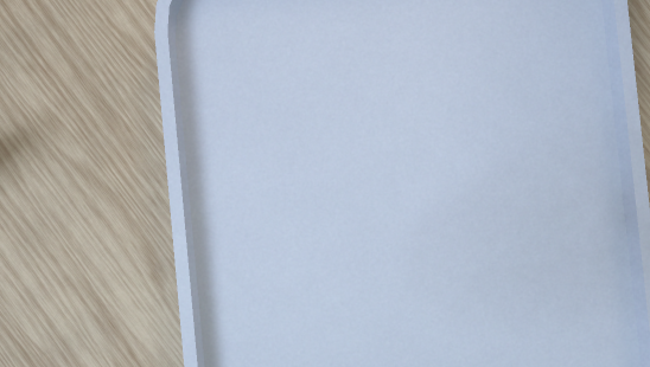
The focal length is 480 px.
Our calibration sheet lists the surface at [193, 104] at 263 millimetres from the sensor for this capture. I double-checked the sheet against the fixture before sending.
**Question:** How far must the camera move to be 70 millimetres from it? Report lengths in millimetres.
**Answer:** 193

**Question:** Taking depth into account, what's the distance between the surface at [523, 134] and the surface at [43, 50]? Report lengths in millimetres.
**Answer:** 260

